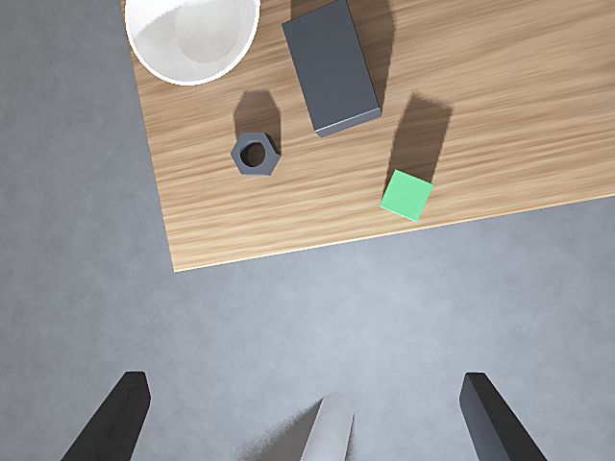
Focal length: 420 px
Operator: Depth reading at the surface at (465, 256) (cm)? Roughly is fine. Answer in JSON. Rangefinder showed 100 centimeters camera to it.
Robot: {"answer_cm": 100}
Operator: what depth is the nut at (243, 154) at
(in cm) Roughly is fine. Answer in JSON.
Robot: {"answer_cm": 39}
